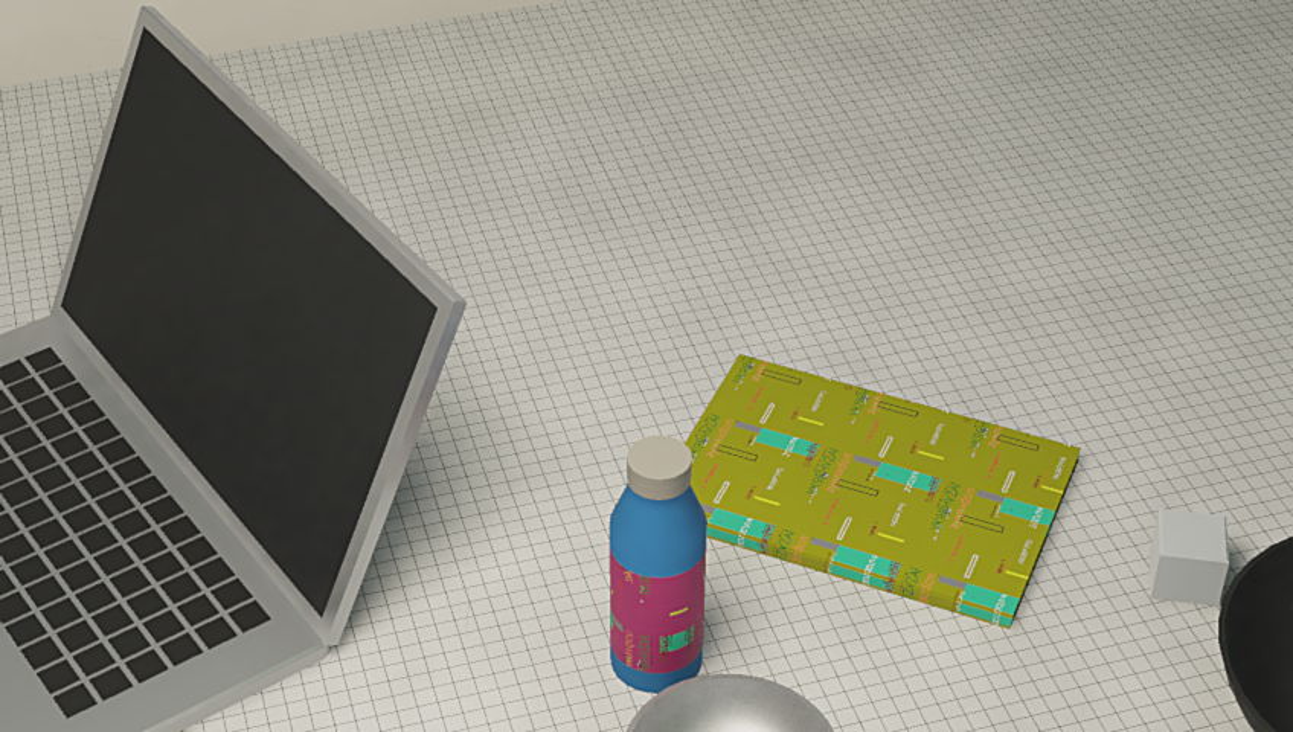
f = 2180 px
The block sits 1.11 metres from the camera.
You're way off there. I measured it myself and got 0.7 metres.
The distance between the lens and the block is 0.7 metres.
